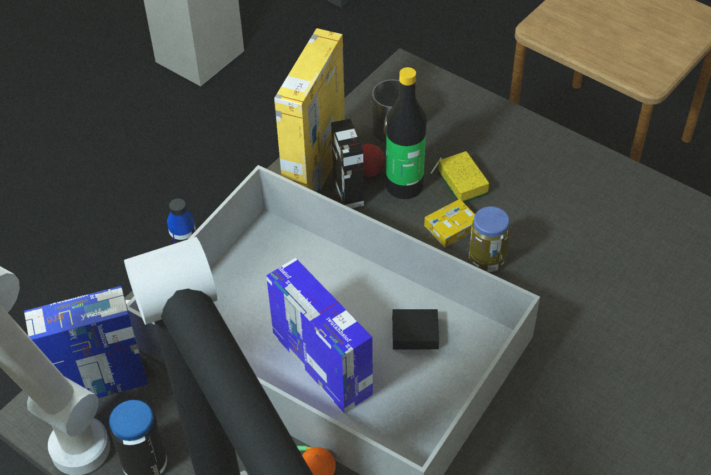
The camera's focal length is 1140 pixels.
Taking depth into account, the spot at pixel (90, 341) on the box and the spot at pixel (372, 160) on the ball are 0.7 m apart.
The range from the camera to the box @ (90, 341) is 1.86 m.
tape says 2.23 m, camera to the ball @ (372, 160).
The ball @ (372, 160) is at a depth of 2.23 m.
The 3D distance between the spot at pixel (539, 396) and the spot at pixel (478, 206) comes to 0.44 m.
